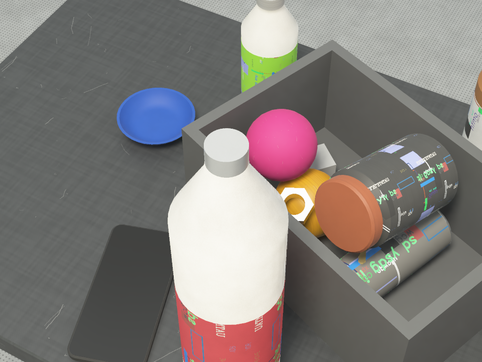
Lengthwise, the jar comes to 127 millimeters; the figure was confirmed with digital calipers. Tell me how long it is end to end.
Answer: 127 millimeters.
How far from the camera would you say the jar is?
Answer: ~713 millimeters.
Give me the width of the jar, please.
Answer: ~69 millimeters.
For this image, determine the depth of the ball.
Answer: ~768 millimeters.
